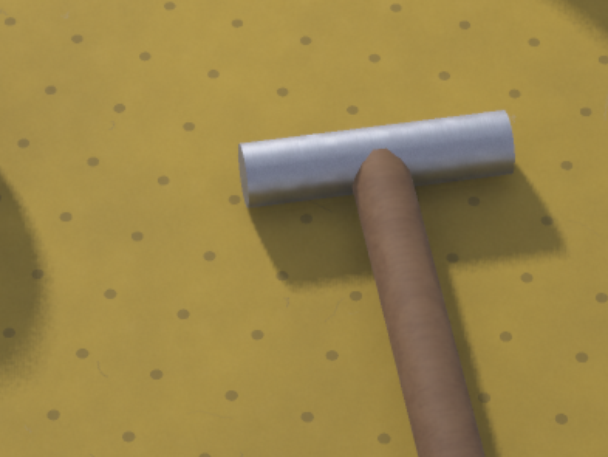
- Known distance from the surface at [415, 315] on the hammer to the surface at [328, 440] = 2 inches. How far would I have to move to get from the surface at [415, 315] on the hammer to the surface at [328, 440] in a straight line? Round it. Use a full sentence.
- In the real scene, the surface at [415, 315] on the hammer and the surface at [328, 440] are separated by 2 inches, point to point.
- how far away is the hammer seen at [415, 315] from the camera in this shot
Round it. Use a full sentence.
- The range from the camera to the hammer seen at [415, 315] is 38 inches.
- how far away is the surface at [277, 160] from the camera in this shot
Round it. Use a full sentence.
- In camera coordinates, the surface at [277, 160] has a depth of 40 inches.
